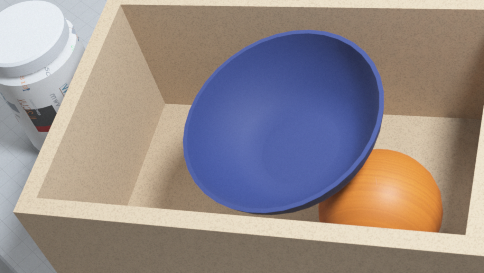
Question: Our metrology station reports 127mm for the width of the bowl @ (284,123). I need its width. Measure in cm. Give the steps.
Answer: Actual size = 12.7 cm, as given
There's nothing to calculate: the width is 12.7 cm.
